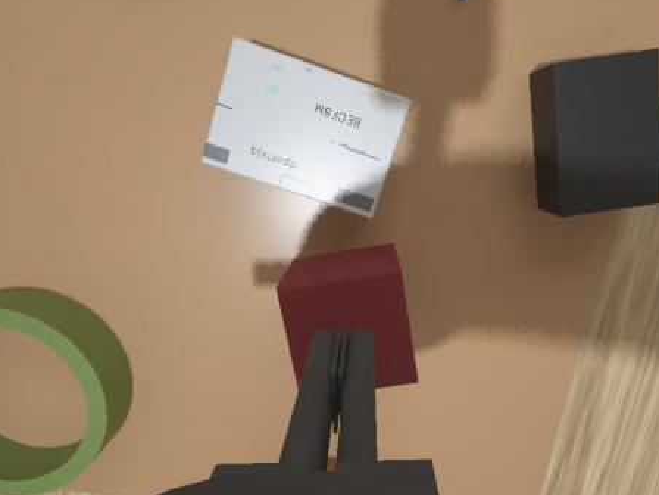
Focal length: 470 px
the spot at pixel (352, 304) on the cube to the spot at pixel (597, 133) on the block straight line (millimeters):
118
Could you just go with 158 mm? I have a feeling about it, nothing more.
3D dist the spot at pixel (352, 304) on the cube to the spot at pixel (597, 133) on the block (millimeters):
118
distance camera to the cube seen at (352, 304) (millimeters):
176
